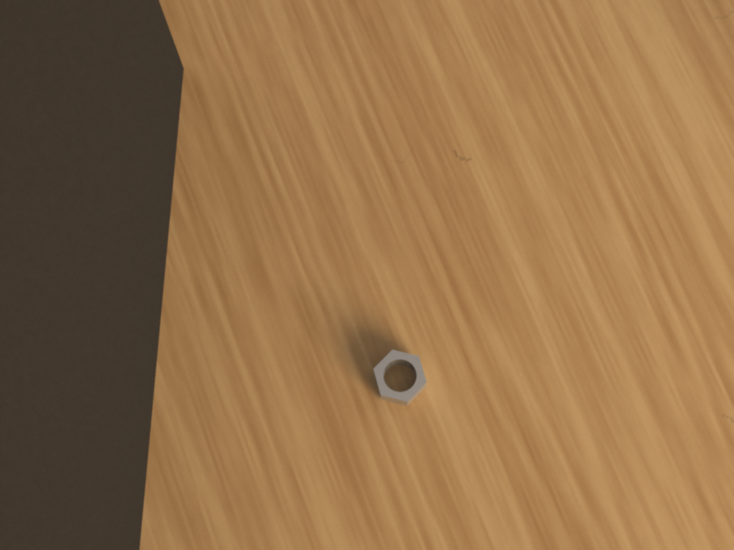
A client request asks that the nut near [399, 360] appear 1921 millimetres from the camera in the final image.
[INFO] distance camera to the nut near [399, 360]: 326 millimetres
